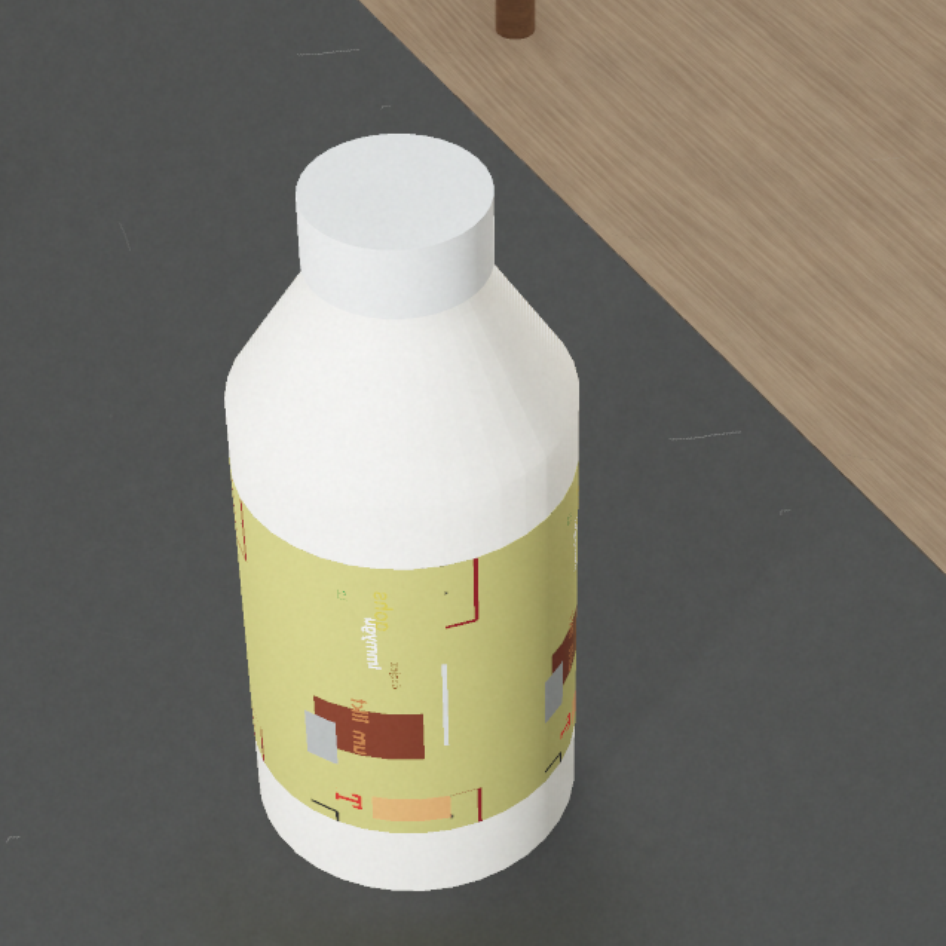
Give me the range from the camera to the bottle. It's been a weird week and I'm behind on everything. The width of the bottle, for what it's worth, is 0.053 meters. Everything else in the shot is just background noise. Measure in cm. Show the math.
True span = 5.3 cm (given)
Opposite edges: (235, 512), (576, 512)
Span in pixels = 576 - 235 = 341 px
Focal length ~ 2880 px
Distance from the camera = focal length * true span / span in pixels = 2880 * 5.3 / 341 = 44.8 cm
